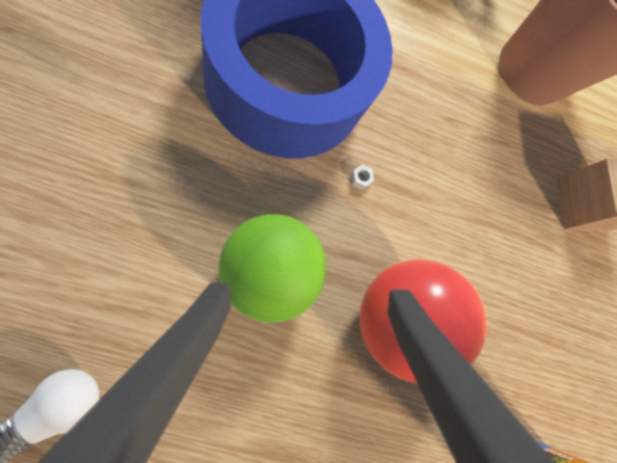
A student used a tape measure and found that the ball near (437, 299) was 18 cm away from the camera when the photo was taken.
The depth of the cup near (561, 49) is 25 cm.
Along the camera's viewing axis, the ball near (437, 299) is 18 cm out.
